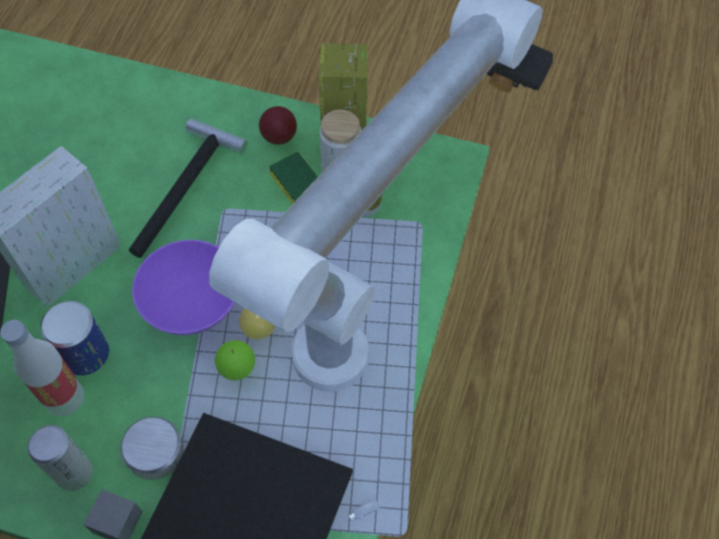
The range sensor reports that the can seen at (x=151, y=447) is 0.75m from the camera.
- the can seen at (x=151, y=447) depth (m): 0.75
